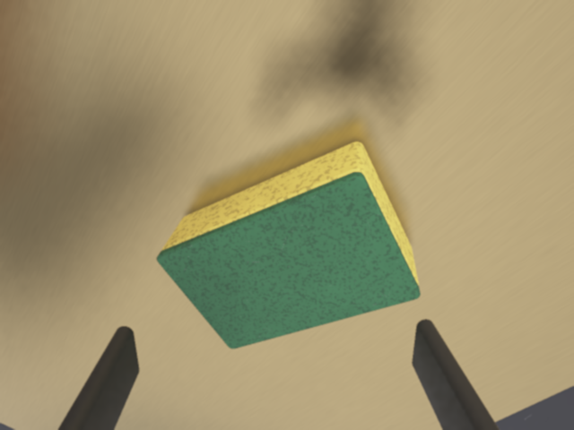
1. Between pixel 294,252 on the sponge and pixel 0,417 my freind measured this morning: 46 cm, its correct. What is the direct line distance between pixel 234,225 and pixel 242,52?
9.2 cm
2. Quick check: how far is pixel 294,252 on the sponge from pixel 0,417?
46 cm
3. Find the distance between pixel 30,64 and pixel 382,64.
19.9 cm
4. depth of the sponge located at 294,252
22.5 cm
